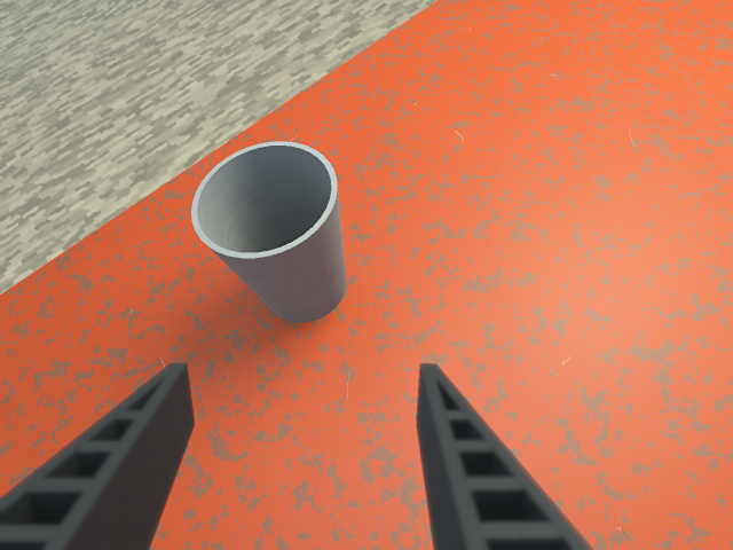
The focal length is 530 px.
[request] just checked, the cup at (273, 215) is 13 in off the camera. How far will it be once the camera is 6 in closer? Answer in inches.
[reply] 7 in.
